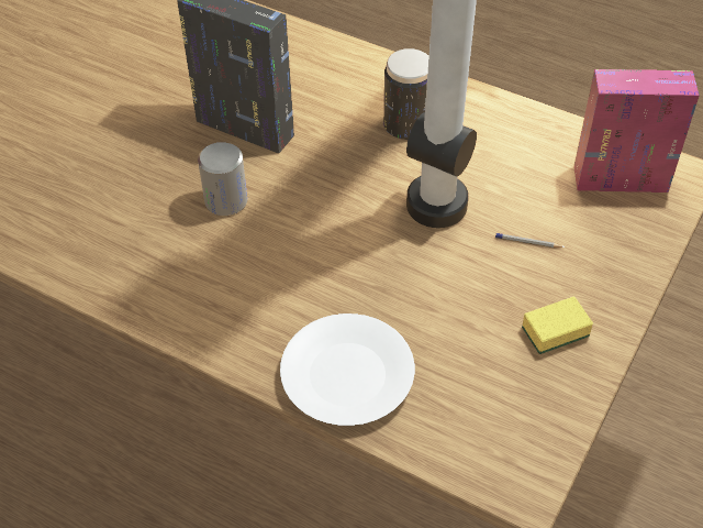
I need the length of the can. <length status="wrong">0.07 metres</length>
0.12 metres.
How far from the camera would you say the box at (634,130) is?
1.74 metres.
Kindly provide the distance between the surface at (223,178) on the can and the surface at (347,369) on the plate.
0.39 metres.
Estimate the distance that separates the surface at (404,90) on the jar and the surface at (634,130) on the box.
0.39 metres.
